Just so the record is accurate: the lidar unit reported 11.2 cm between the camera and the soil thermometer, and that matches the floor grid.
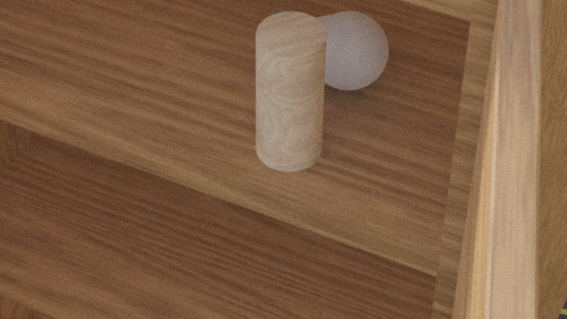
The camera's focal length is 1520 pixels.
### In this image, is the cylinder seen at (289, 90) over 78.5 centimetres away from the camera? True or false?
False.

